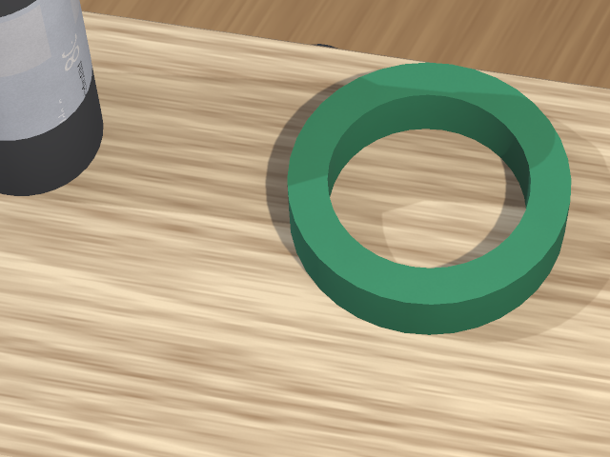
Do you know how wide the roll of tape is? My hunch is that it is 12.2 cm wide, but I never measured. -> about 10.5 cm
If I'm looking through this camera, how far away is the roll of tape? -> about 79.4 cm
